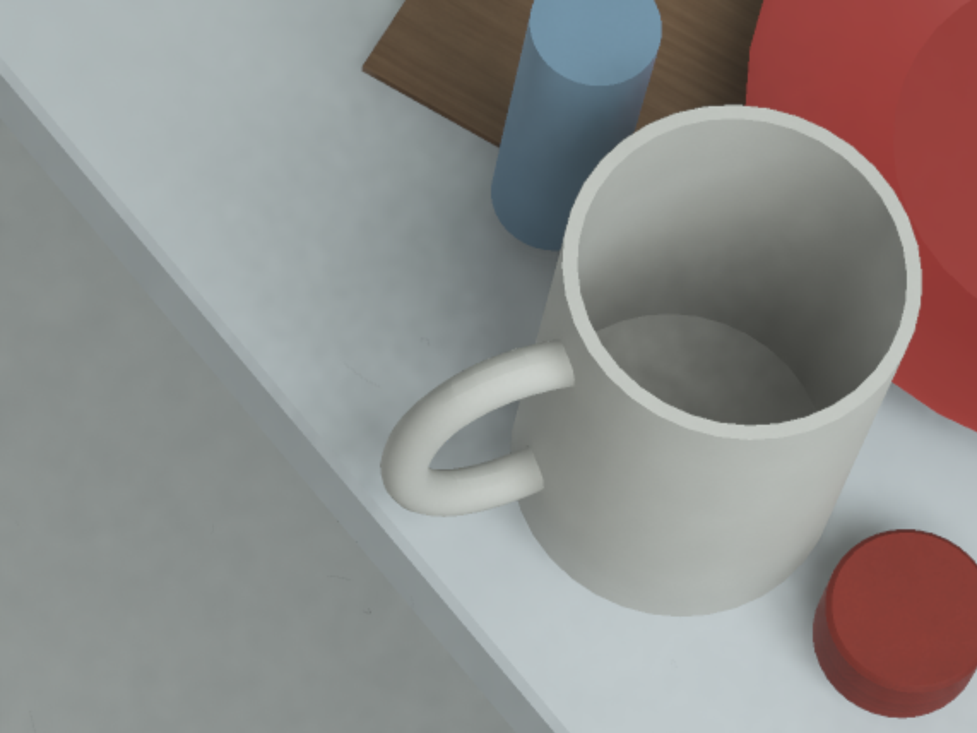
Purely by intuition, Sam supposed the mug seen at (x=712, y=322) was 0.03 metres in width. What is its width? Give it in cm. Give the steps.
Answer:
Distance from the camera ~ 97.5 cm
Endpoints: (551, 290), (866, 433)
Size in the image = sqrt((866 - 551)**2 + (433 - 290)**2) = 346 px
Focal length ~ 4850 px
True size = distance from the camera * size in the image / focal length = 97.5 * 346 / 4850 = 7.0 cm
